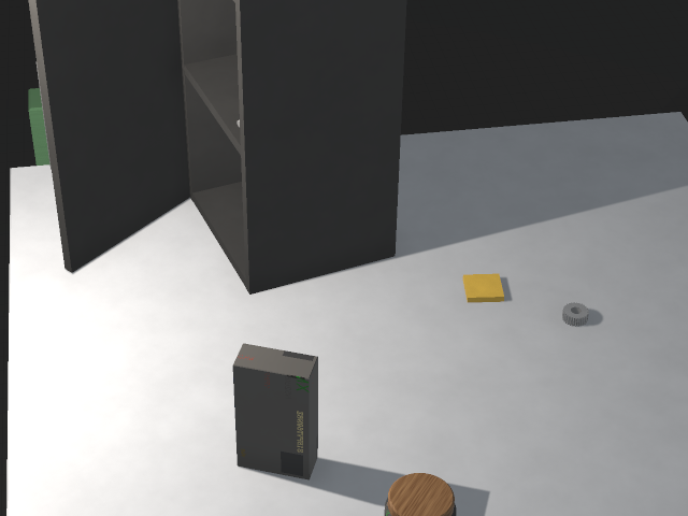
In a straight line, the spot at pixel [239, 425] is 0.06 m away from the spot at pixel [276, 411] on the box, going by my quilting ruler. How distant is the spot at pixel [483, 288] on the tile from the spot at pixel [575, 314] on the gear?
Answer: It comes to 0.14 m.
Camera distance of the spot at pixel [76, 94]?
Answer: 1.95 m from the camera.
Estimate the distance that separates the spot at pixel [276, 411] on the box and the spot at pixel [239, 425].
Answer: It comes to 0.06 m.
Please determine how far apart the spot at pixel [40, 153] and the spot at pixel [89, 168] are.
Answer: 1.06 m
